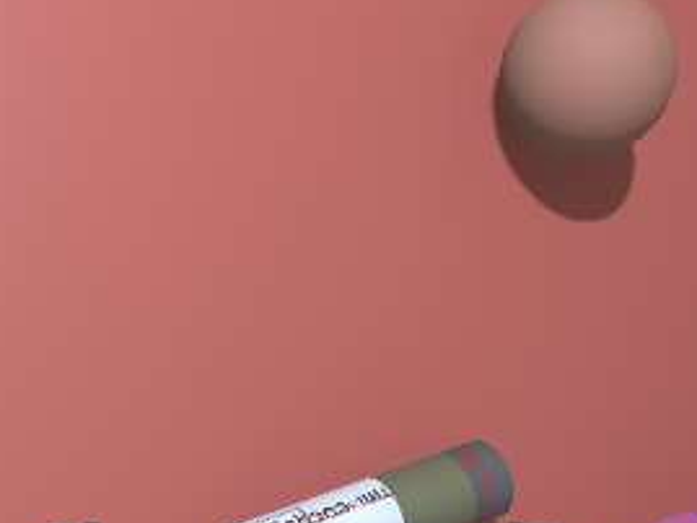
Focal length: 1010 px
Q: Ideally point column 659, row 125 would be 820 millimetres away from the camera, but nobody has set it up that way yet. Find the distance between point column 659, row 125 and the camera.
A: It's about 288 millimetres away.
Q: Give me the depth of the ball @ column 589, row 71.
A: That's 228 millimetres.
